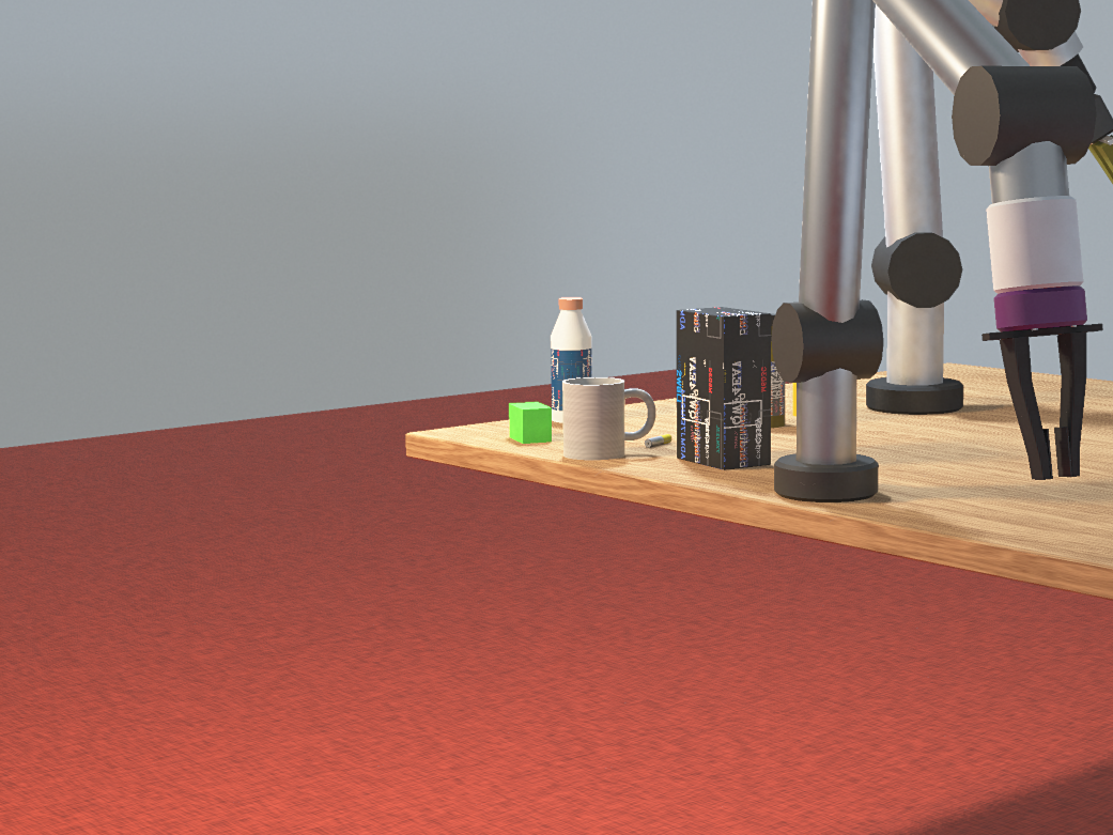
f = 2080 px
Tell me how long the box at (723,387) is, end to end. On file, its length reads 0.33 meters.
0.33 meters.
